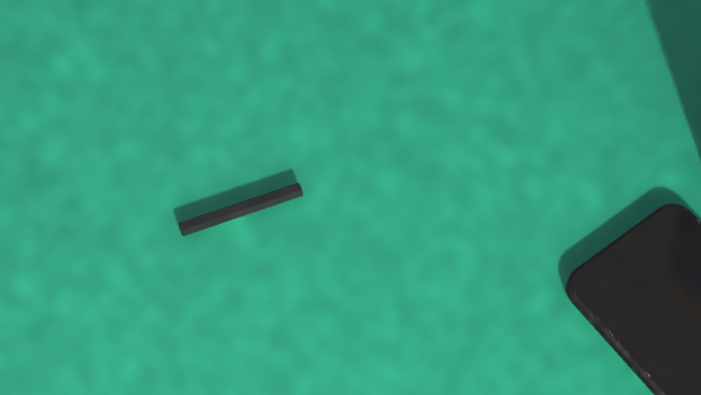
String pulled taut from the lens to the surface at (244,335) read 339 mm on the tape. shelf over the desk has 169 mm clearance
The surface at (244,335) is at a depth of 339 mm.
